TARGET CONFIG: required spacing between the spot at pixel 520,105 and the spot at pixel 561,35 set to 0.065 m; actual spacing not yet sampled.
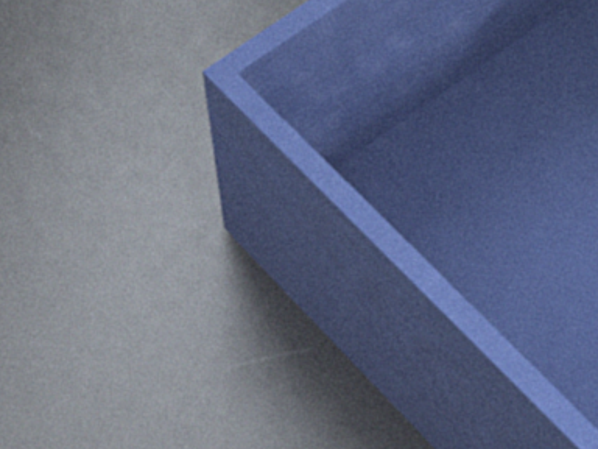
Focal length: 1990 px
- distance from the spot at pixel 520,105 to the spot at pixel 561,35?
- Approx. 0.047 m
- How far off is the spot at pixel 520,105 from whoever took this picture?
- Approx. 0.945 m
